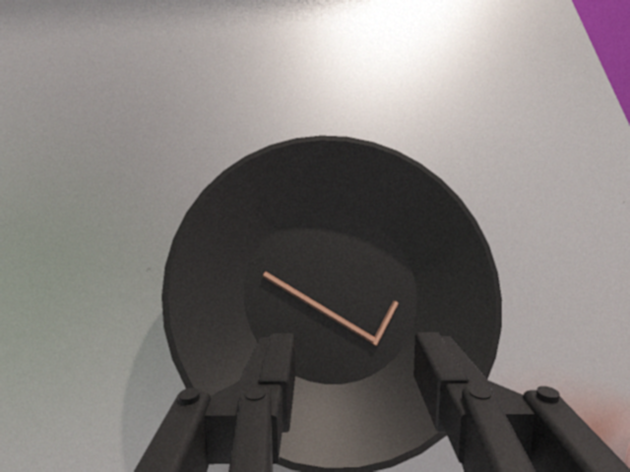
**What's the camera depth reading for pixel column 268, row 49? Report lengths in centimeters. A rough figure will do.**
Measured from the camera, pixel column 268, row 49 is 27cm away.

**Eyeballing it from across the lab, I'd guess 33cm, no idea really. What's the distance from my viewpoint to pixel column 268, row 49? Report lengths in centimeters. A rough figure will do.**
The camera sees pixel column 268, row 49 at a depth of 27cm.

